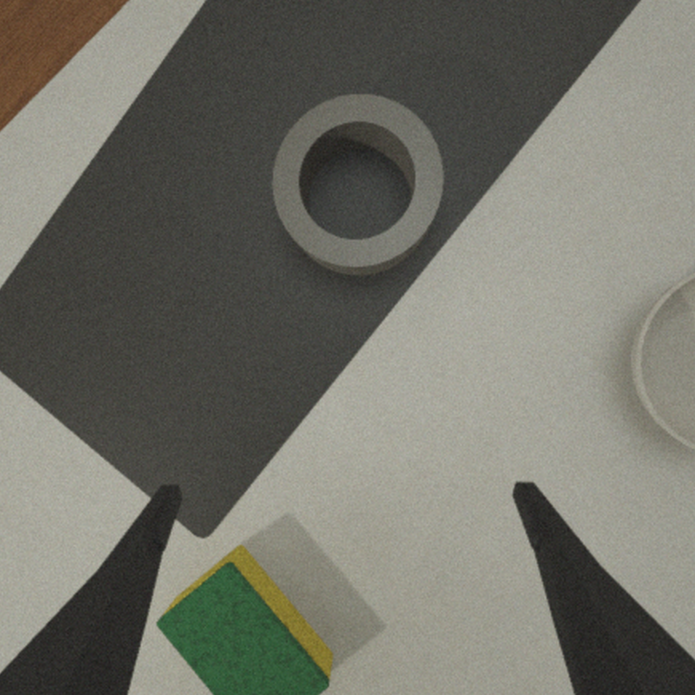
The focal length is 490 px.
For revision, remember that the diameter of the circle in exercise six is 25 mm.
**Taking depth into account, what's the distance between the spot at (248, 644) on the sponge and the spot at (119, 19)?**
478 mm

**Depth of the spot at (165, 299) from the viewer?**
379 mm

